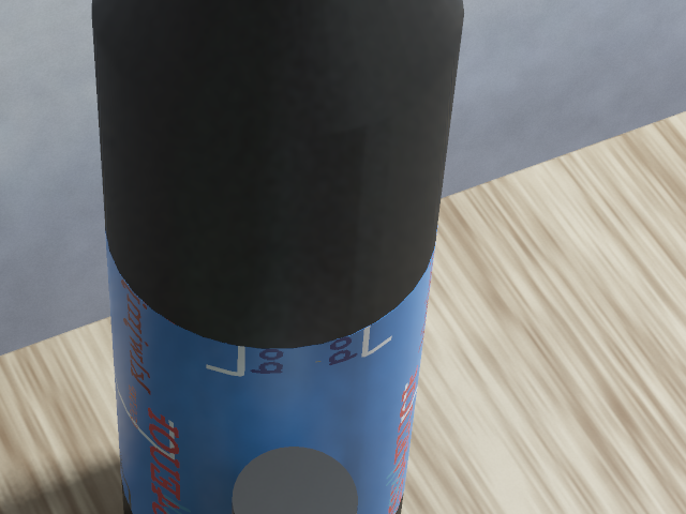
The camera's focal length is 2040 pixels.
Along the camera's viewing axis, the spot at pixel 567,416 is 696 millimeters out.
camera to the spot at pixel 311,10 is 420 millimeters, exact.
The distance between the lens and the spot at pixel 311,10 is 420 millimeters.
